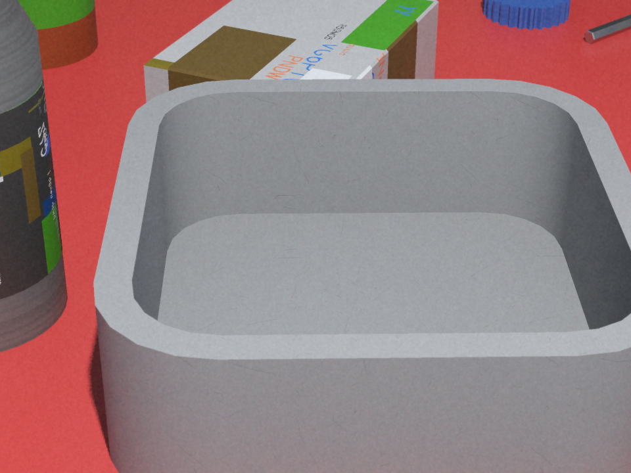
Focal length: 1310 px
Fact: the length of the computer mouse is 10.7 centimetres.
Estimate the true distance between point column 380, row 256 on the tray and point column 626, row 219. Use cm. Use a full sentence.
As the crow flies, point column 380, row 256 on the tray to point column 626, row 219 is 7.7 centimetres.
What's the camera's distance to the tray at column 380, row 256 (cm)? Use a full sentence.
In camera coordinates, the tray at column 380, row 256 has a depth of 35 centimetres.
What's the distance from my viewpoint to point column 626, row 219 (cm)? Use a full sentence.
Point column 626, row 219 is at a depth of 29.3 centimetres.
